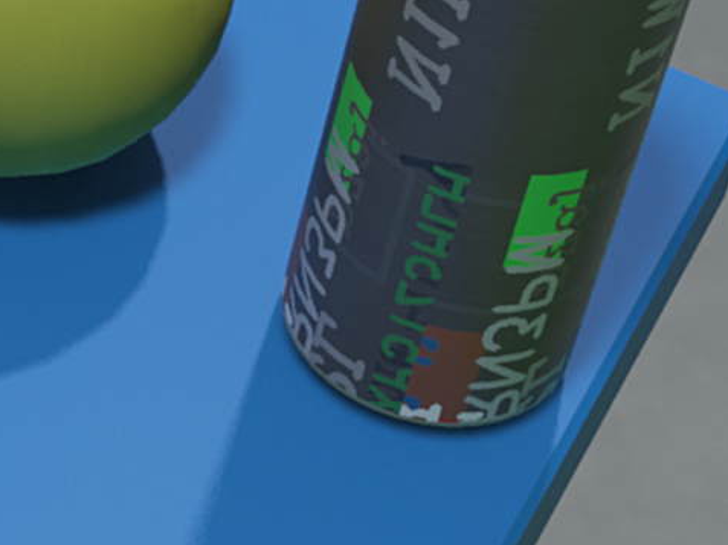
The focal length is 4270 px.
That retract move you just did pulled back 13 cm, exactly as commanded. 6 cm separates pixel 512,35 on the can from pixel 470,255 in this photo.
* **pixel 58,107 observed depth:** 90 cm
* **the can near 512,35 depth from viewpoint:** 83.9 cm
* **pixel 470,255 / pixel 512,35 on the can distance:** 6 cm
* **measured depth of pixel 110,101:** 90.5 cm
